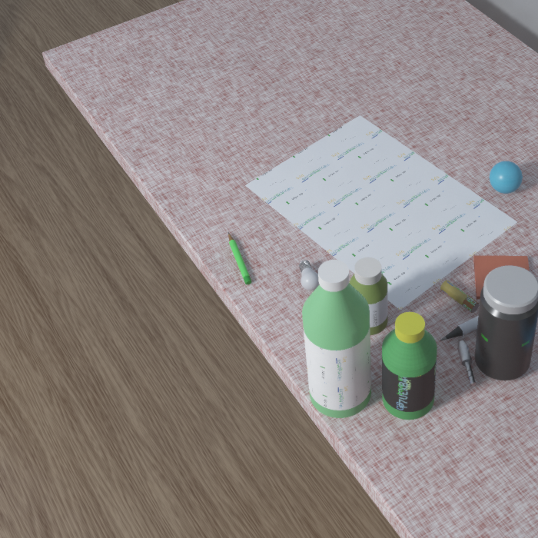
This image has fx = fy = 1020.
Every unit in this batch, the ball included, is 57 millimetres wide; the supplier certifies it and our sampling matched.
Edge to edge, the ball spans 57 millimetres.
